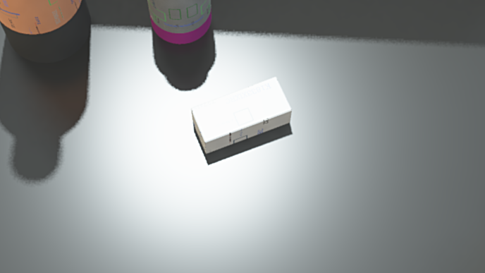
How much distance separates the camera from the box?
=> It's about 56.3cm away.
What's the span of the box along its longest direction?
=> Around 6.2cm long.
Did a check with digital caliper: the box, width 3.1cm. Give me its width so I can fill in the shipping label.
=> From what you told me, 3.1cm.
